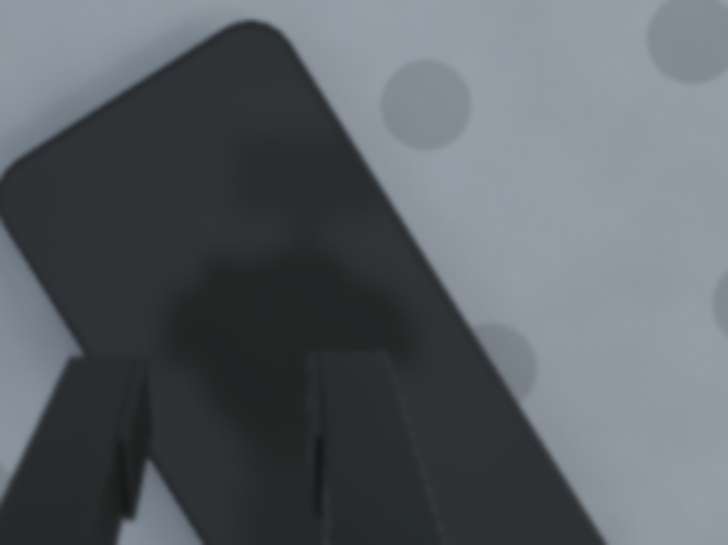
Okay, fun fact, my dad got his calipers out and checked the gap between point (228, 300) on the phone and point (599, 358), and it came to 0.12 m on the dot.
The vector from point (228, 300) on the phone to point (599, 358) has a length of 0.12 m.
